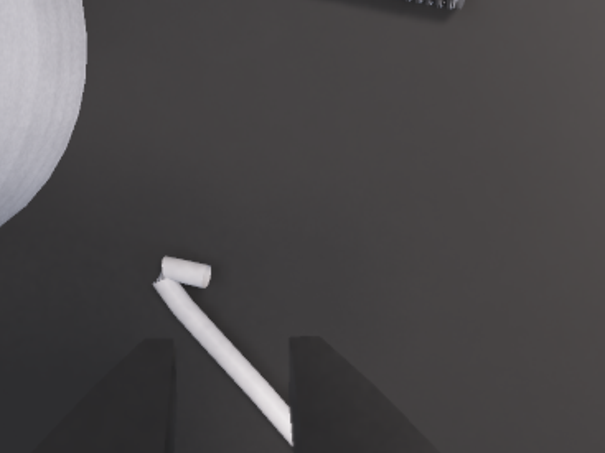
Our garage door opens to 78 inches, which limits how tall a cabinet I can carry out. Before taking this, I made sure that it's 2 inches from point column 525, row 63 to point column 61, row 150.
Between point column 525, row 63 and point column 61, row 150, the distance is 2 inches.
